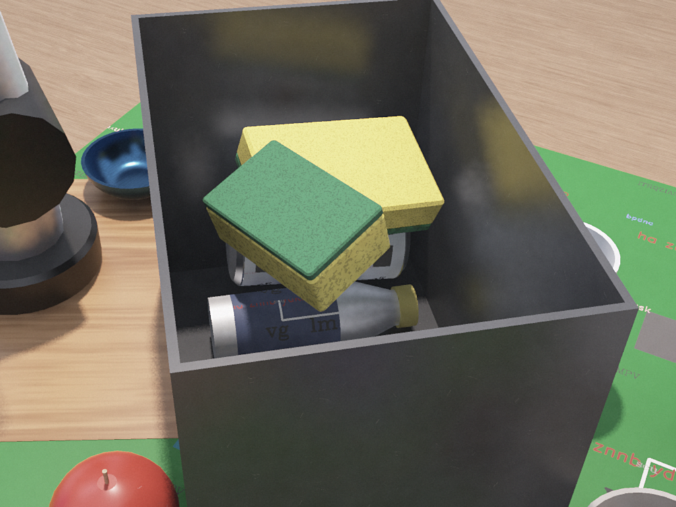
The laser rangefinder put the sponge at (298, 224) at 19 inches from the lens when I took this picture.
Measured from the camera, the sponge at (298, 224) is 19 inches away.
